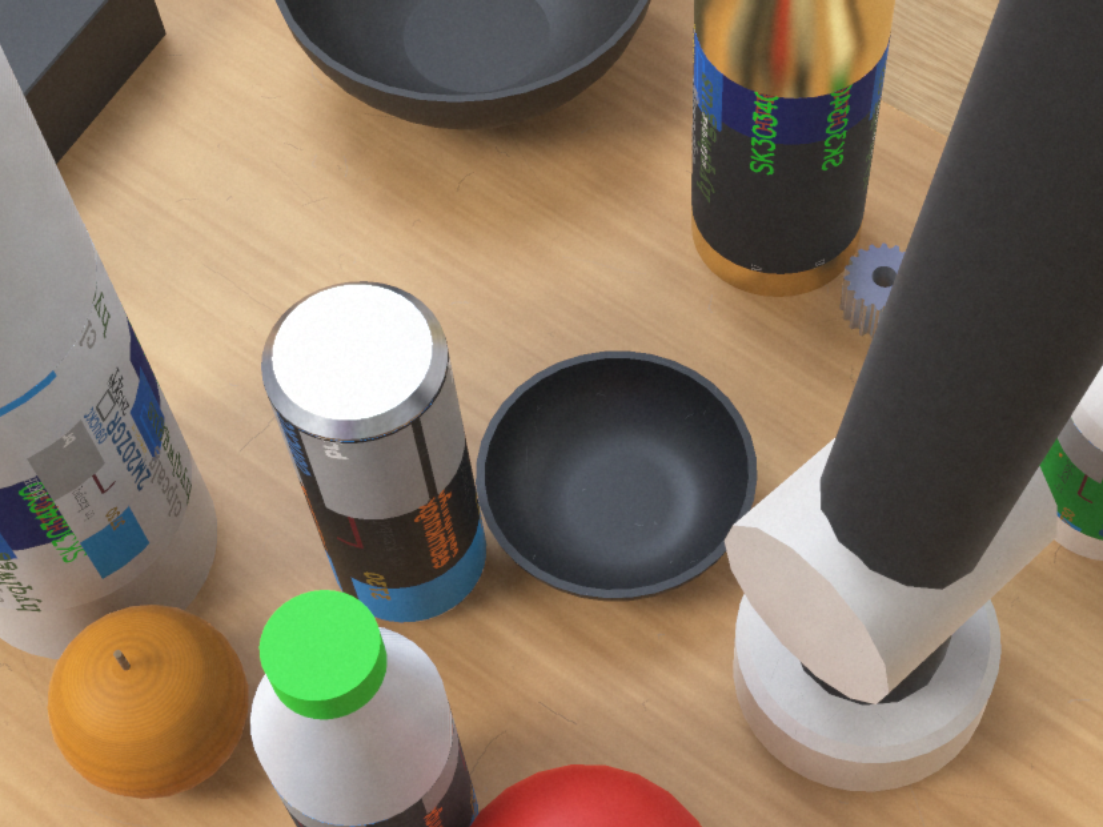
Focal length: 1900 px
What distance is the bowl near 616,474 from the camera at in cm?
66.7 centimeters
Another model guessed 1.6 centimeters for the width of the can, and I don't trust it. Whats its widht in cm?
5.1 centimeters
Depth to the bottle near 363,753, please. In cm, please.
49.2 centimeters
